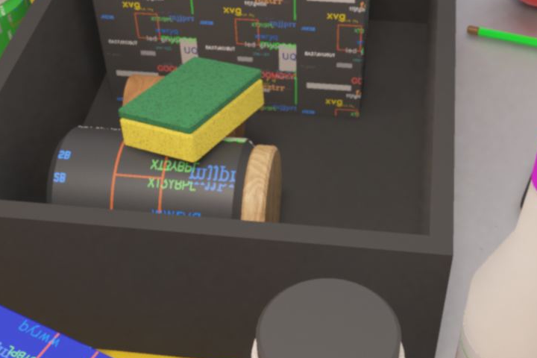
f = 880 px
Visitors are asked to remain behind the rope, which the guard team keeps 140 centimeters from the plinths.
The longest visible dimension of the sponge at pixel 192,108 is 9.5 centimeters.
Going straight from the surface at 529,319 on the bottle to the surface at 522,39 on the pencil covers 45.5 centimeters.
